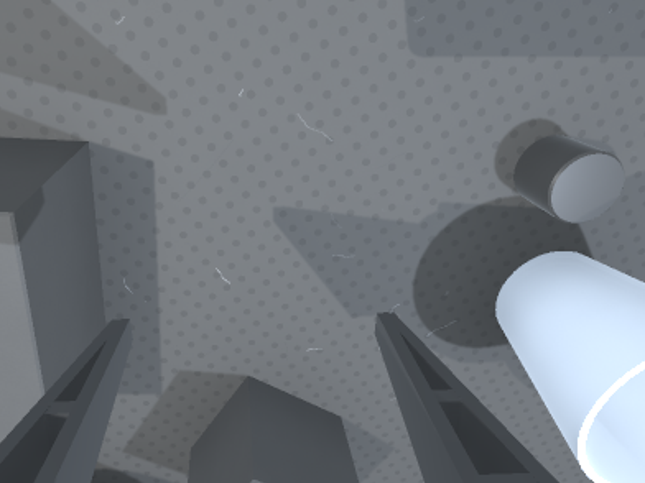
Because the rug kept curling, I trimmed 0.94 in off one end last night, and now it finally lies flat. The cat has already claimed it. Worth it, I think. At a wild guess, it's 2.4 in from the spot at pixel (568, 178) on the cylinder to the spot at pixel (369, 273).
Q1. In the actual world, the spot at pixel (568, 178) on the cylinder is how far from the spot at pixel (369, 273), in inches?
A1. Around 3.5 in, point to point.

